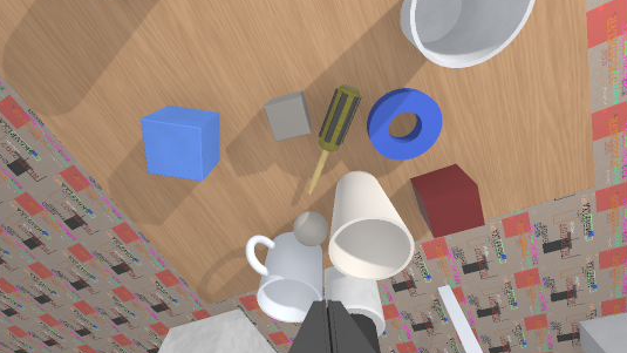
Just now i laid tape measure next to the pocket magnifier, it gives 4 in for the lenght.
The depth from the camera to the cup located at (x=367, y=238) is 12 in.
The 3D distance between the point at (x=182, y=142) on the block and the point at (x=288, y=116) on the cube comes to 4.1 in.
